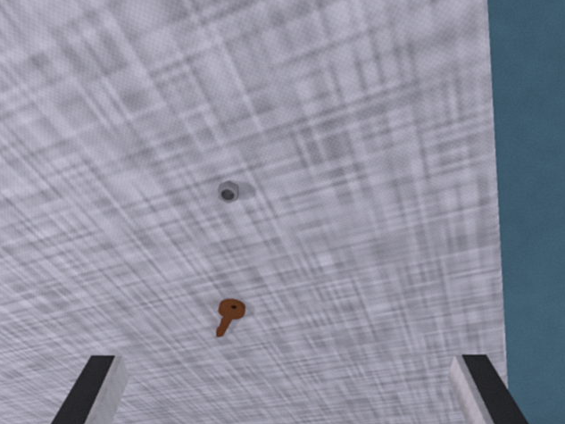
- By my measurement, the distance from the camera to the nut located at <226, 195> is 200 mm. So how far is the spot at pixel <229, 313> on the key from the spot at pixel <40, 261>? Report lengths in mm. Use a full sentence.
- The direct distance between the spot at pixel <229, 313> on the key and the spot at pixel <40, 261> works out to 126 mm.
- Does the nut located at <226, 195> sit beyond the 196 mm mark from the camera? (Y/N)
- Y
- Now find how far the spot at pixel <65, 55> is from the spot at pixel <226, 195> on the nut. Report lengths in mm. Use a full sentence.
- Measured point to point, the spot at pixel <226, 195> on the nut and the spot at pixel <65, 55> are 93 mm apart.
